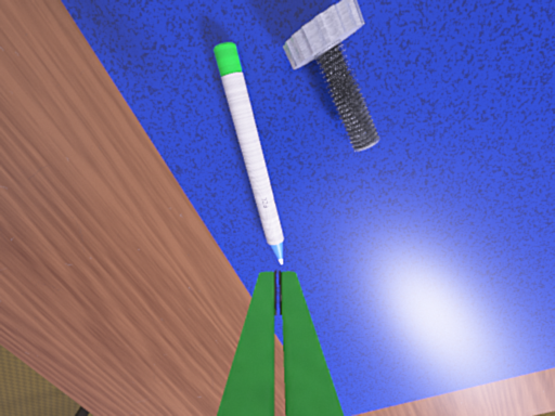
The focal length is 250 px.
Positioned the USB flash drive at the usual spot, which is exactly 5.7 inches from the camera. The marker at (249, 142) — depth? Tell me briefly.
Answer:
The depth is 5.9 inches.
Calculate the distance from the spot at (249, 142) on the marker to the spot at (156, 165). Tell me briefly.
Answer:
Estimated: 2.8 inches.
